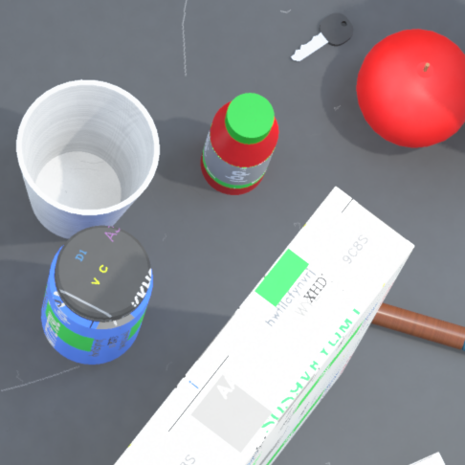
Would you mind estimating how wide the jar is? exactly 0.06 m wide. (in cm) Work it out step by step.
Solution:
Actual size = 6.0 cm (from the question)
There's nothing to calculate: the width is 6.0 cm.
